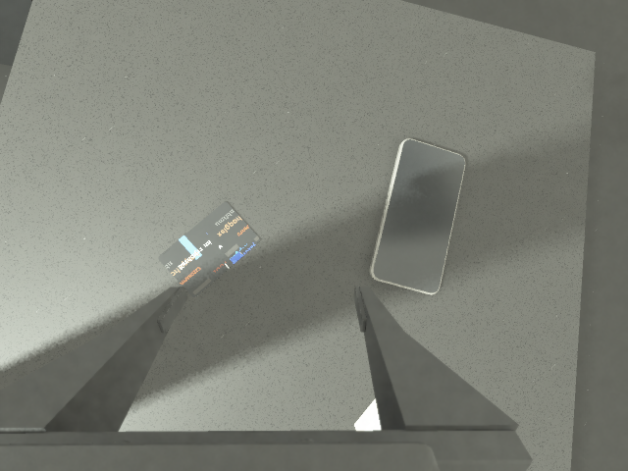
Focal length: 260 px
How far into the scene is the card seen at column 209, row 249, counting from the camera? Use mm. 263 mm
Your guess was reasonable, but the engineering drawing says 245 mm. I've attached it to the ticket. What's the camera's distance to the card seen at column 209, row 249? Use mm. 245 mm
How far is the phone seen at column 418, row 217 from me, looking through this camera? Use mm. 262 mm
